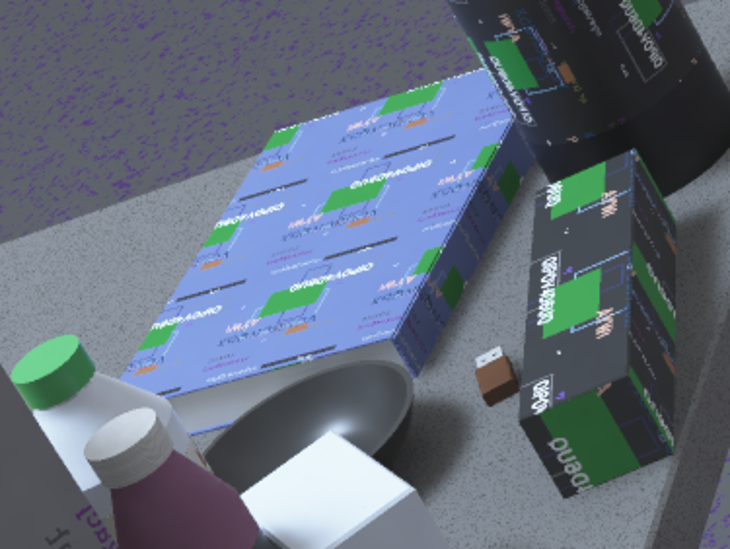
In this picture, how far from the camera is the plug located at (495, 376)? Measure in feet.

5.7 ft.

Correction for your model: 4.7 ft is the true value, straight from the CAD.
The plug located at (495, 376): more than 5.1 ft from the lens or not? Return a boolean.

False

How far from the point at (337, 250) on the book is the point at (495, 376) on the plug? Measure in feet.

Straight line: 0.5 ft.

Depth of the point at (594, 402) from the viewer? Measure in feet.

It's 4.4 ft away.

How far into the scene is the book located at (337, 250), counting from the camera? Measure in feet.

It's 5.1 ft away.

